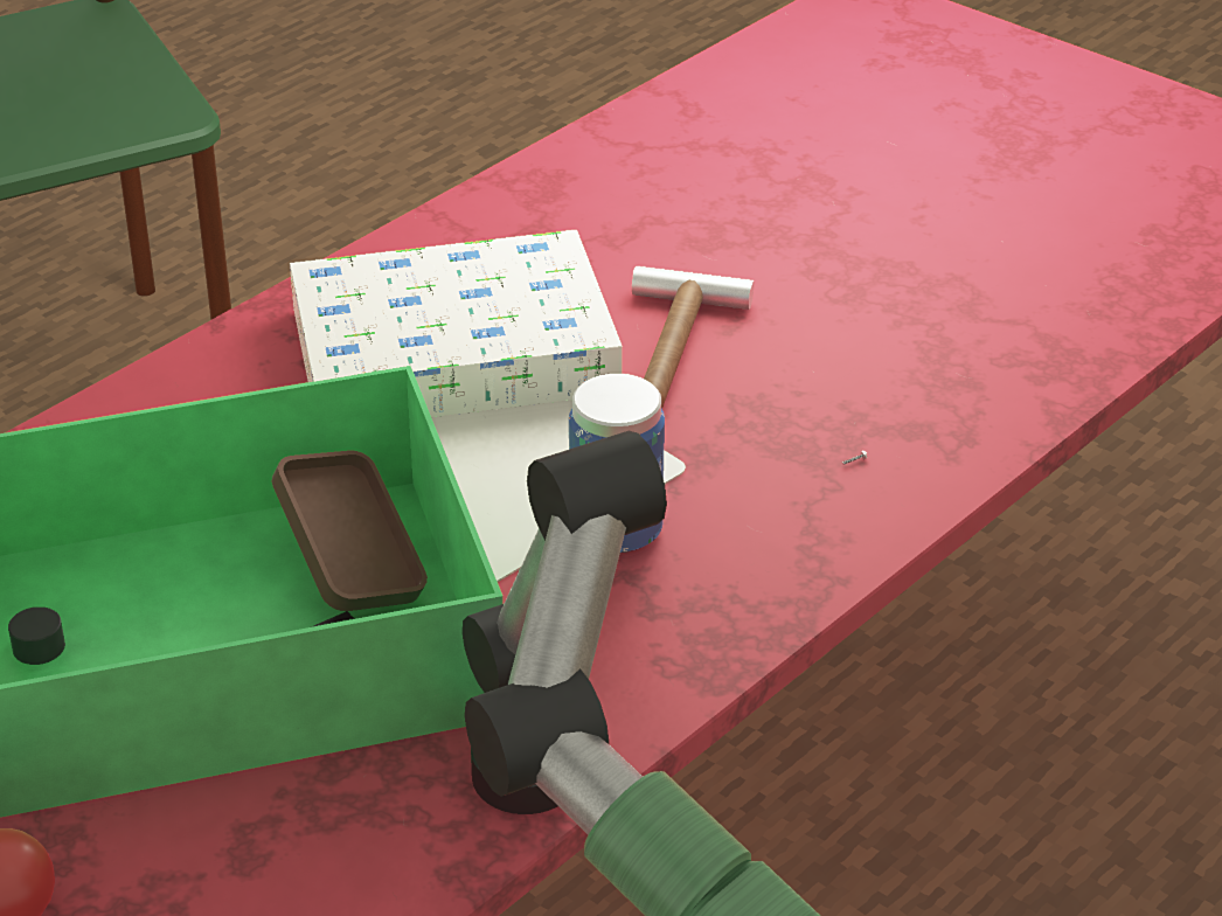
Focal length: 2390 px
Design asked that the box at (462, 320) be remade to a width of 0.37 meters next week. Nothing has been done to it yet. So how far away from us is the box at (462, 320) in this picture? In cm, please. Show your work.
Real size ≈ 27.3 cm
Endpoints: (301, 347), (608, 311)
Size in the image = sqrt((608 - 301)^2 + (347 - 311)^2) = 309 px
Depth = focal length * real size / size in the image = 2390 * 27.3 / 309 = 211.2 cm
